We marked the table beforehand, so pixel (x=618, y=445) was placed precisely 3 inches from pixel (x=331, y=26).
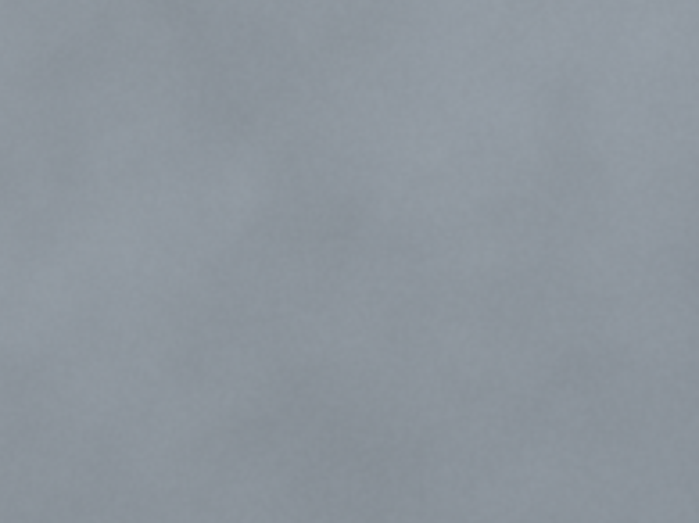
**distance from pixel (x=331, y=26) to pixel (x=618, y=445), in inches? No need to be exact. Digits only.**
3

